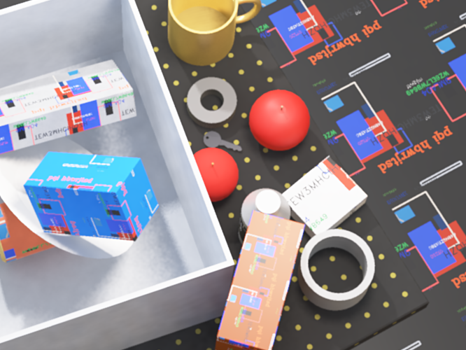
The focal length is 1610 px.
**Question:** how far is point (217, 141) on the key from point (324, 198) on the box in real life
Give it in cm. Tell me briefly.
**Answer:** About 16 centimetres, straight-line.

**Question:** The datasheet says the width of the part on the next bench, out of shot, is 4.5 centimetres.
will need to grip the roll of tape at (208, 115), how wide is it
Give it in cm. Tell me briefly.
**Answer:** The roll of tape at (208, 115): about 7 centimetres.

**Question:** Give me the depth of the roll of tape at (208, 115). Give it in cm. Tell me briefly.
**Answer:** About 215 centimetres.

